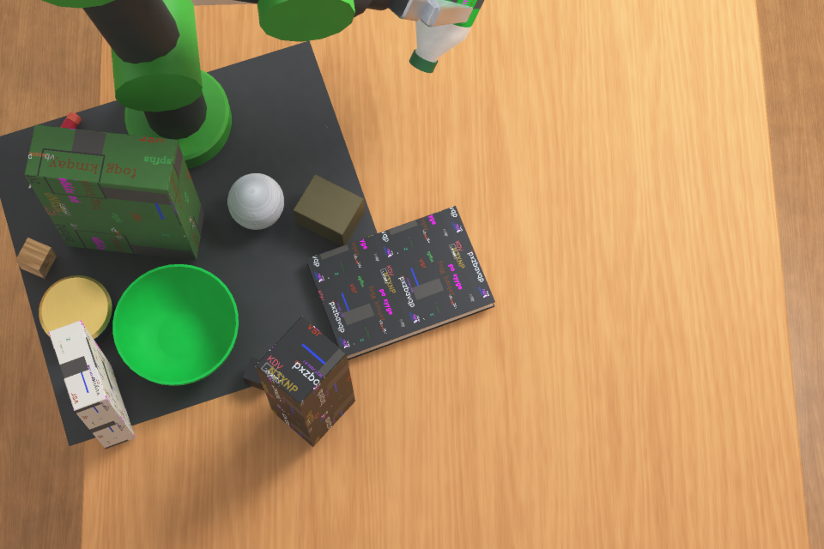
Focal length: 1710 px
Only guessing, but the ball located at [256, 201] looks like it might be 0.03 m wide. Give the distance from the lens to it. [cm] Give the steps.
True span ~ 6.5 cm
Edge pixels: (227, 201), (283, 201)
Span in pixels = 283 - 227 = 56 px
Depth = focal length * true span / span in pixels = 1710 * 6.5 / 56 = 198.5 cm
